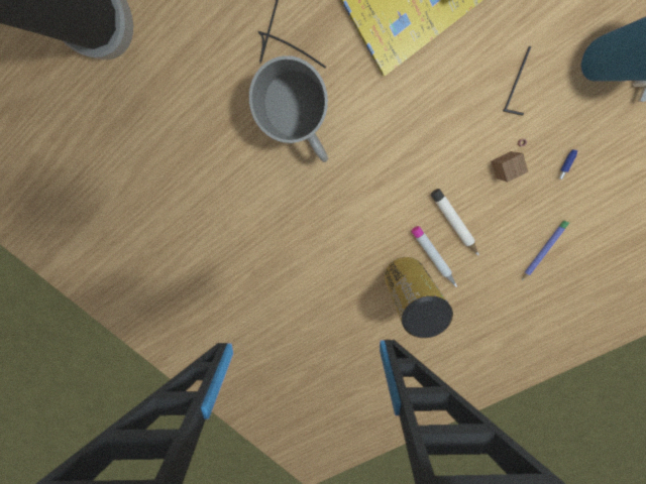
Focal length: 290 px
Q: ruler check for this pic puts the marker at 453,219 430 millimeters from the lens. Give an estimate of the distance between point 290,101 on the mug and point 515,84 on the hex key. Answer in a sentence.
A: It comes to 290 millimeters.
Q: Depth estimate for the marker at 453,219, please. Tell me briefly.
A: Depth: 430 millimeters.
